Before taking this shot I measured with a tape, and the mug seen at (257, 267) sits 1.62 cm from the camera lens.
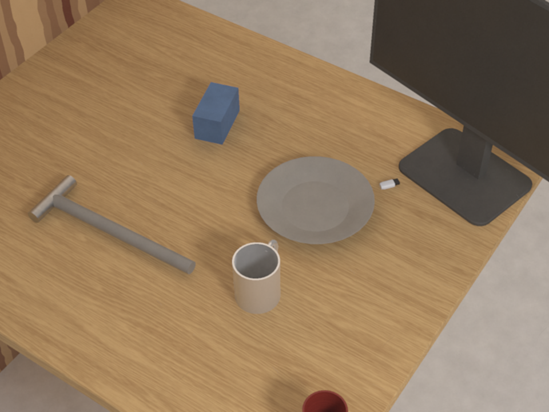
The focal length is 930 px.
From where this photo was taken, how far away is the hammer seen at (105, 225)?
1.7 meters
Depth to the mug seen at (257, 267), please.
1.62 cm can't be right. It looks like about 1.62 meters.
